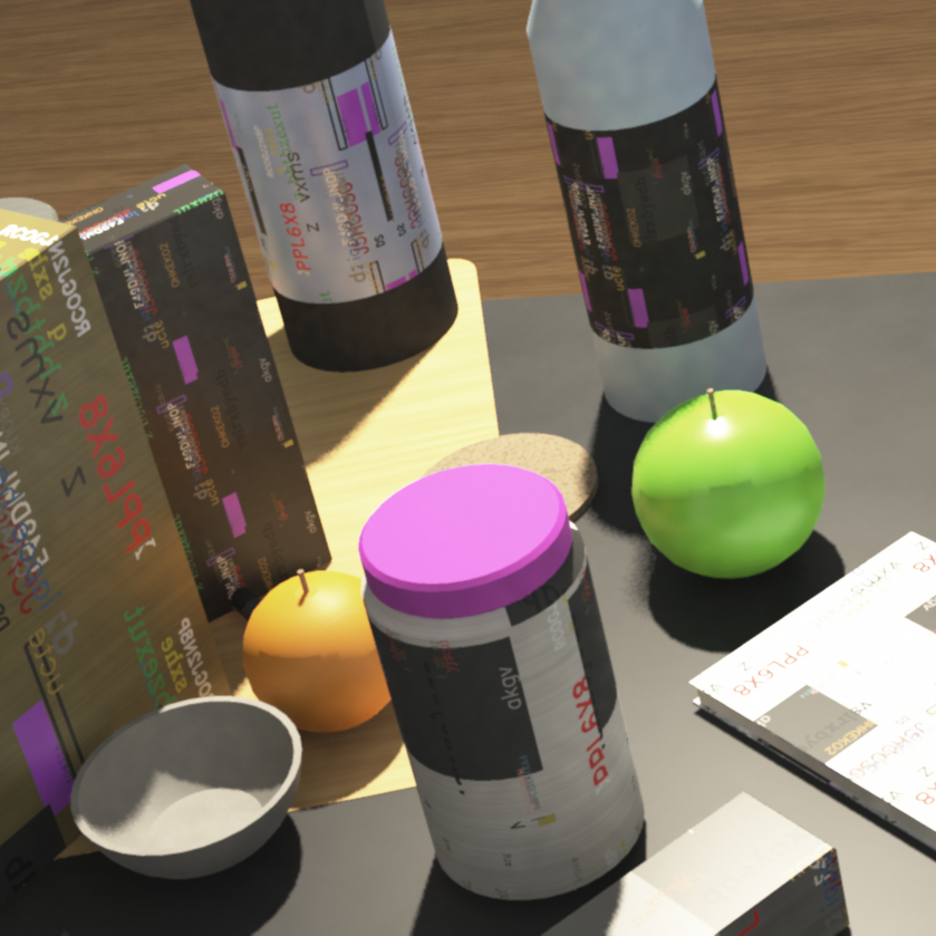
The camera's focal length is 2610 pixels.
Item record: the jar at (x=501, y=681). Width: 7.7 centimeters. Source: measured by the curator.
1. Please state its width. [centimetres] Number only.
7.7
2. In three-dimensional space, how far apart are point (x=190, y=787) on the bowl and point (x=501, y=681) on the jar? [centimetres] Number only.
19.8
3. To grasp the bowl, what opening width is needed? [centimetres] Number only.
8.9
